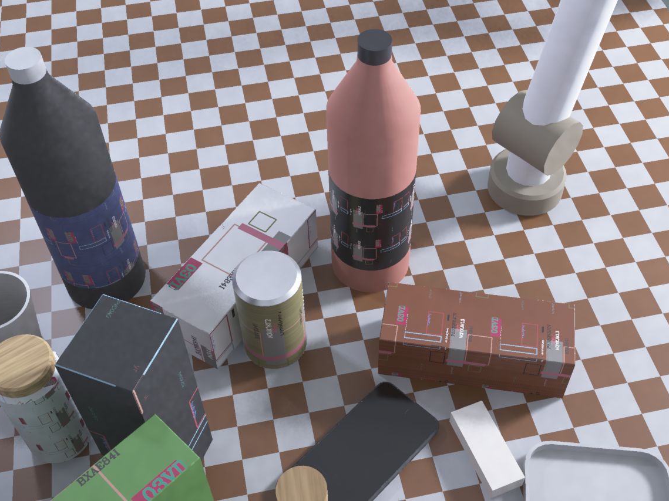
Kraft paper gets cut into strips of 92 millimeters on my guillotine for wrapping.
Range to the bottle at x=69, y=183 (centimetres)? 80.2 centimeters
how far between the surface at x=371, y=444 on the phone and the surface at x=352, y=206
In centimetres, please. 23.3 centimeters
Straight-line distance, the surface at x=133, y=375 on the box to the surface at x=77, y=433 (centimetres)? 20.5 centimeters
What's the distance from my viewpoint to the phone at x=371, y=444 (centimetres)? 84 centimeters
